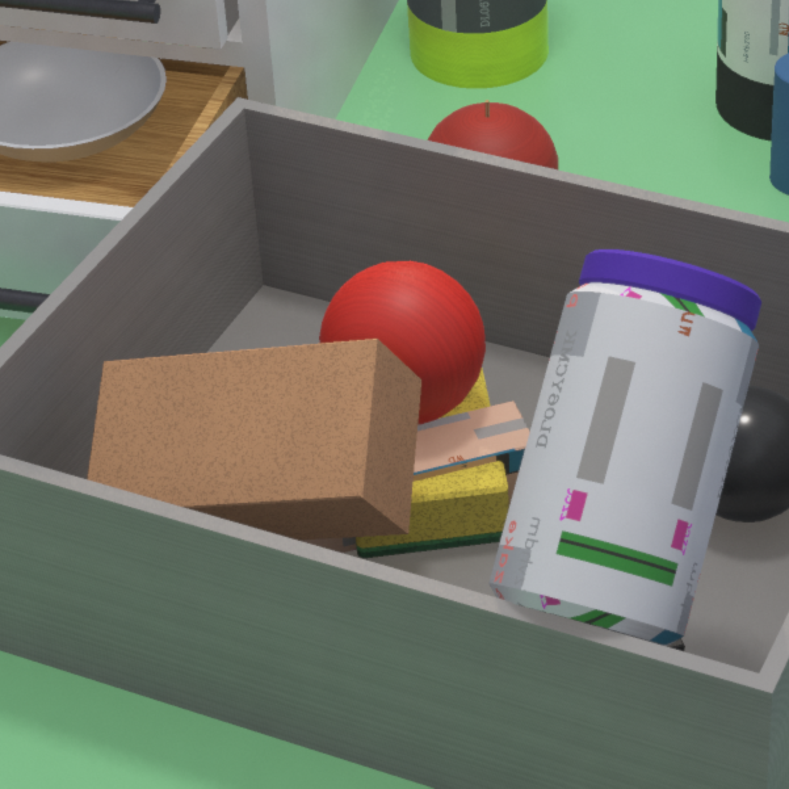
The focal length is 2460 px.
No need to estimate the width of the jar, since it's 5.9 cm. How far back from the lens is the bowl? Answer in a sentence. That's 107.1 cm.
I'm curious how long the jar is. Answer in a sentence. It's 10.9 cm long.
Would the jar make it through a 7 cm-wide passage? Yes
